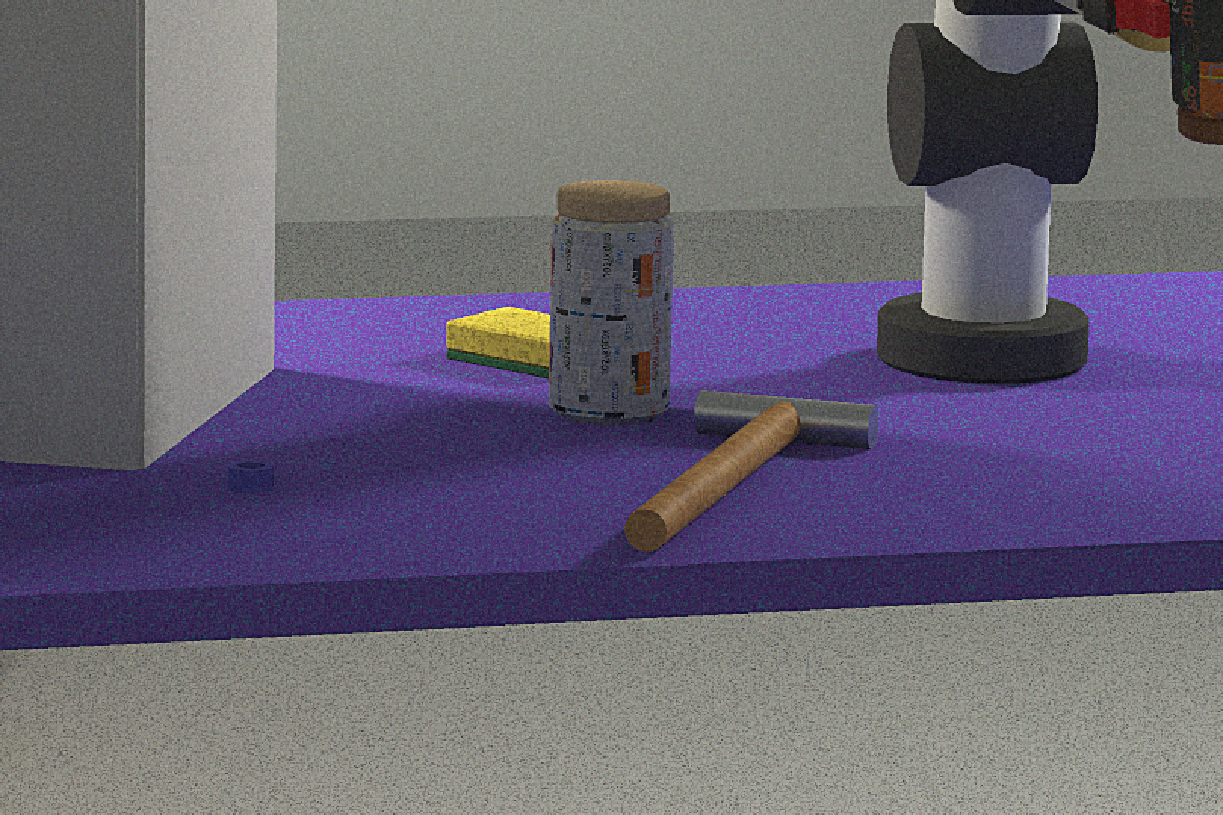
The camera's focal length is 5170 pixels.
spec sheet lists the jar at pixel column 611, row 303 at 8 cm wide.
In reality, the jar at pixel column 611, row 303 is 8 cm wide.
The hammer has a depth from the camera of 326 cm.
